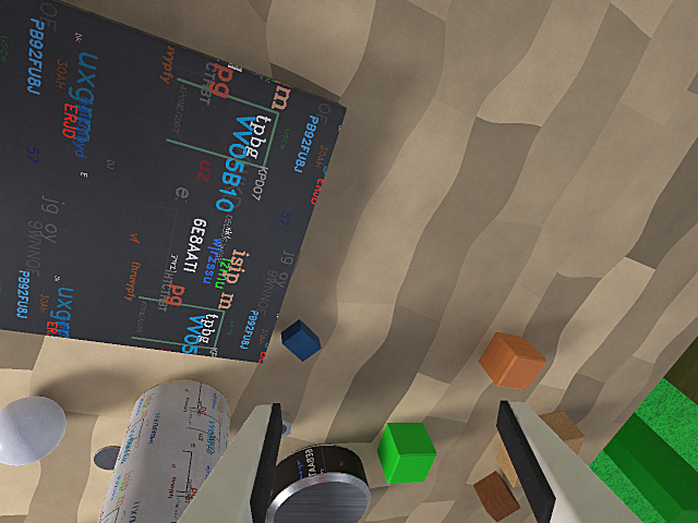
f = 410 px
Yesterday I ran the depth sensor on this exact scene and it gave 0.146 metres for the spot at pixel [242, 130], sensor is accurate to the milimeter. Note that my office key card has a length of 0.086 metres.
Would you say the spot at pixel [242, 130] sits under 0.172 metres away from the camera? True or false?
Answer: true
